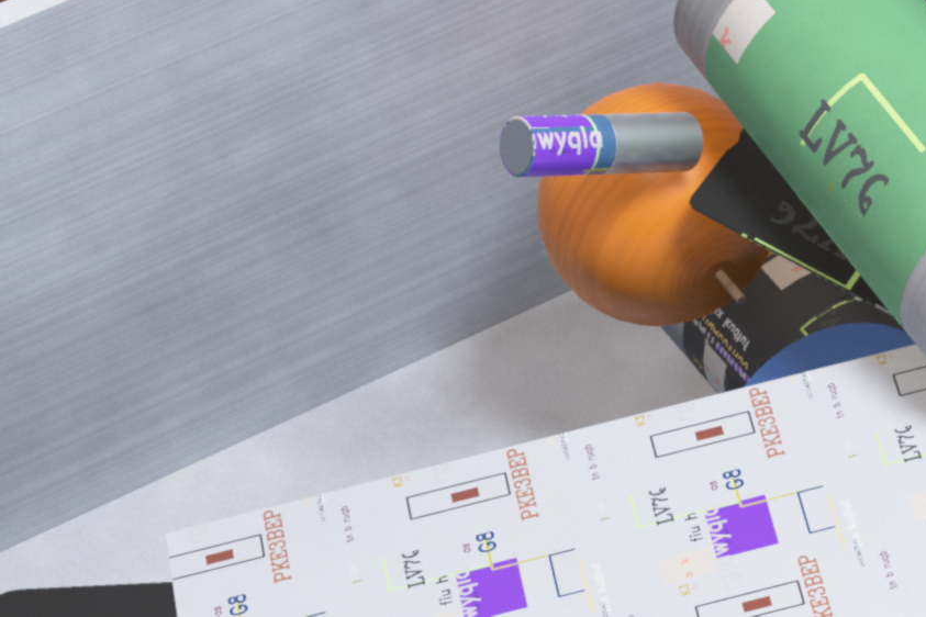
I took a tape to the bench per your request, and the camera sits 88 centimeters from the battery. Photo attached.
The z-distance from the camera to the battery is 88 centimeters.
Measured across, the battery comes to 1 centimeter.
